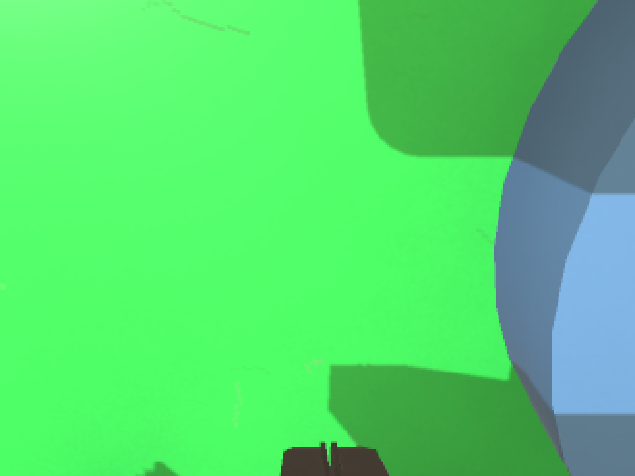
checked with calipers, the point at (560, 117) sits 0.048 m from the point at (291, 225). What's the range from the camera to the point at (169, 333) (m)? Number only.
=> 0.148
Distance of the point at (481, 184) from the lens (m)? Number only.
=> 0.14
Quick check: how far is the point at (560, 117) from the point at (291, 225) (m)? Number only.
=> 0.048
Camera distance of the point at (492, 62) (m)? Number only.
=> 0.131
